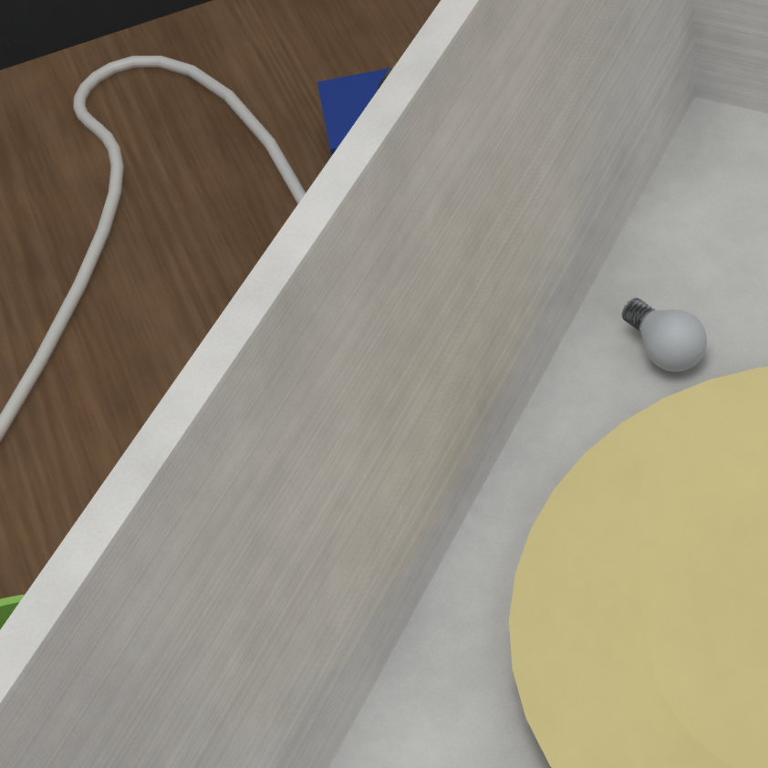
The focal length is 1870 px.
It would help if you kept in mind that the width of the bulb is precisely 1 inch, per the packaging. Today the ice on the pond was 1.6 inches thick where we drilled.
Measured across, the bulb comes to 1 inch.
